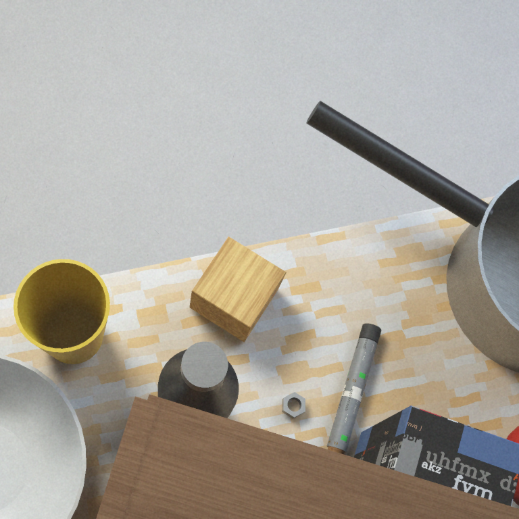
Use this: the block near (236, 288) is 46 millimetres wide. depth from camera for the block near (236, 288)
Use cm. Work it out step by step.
Actual size = 4.6 cm (from the question)
Edge pixels: (206, 269), (266, 307)
Apparent size = sqrt((266 - 206)^2 + (307 - 269)^2) = 71 px
Focal length ≈ 930 px
Depth = focal length * actual size / apparent size = 930 * 4.6 / 71 = 60.3 cm
